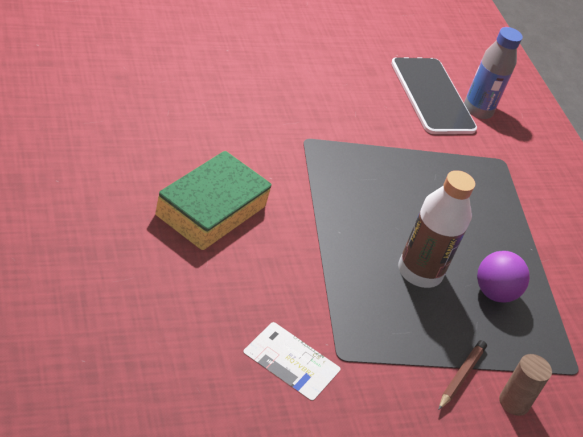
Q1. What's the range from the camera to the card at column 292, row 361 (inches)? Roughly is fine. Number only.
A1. 41

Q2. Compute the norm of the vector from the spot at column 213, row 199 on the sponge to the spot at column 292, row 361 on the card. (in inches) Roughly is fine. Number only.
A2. 8

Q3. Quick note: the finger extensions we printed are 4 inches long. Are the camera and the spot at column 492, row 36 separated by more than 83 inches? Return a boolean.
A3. false

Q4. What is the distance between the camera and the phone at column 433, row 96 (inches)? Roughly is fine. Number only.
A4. 56

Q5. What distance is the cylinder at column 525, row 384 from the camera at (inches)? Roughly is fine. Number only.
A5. 41

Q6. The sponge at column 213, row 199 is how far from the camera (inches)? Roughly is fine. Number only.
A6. 45

